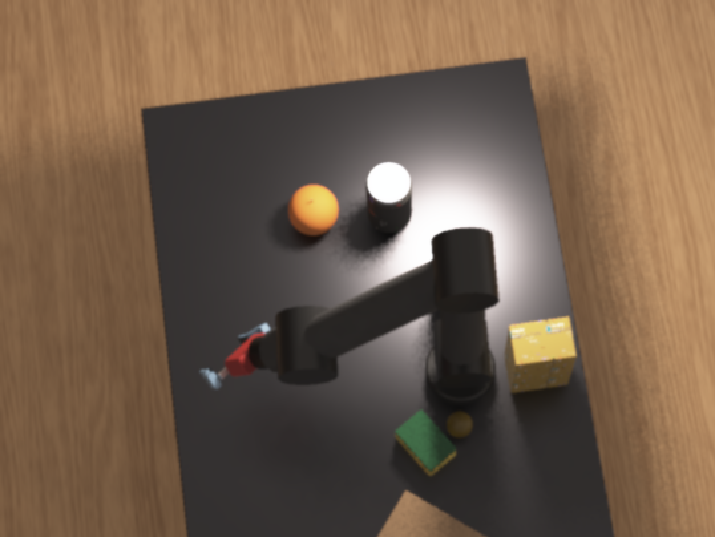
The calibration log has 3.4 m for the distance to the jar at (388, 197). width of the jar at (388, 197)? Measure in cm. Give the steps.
Distance from the camera = 340.0 cm (your figure)
Opposite edges: (367, 198), (411, 198)
Apparent size = 411 - 367 = 44 px
Focal length ≈ 1710 px
Physical size = distance from the camera × apparent size / focal length = 340.0 × 44 / 1710 = 8.7 cm
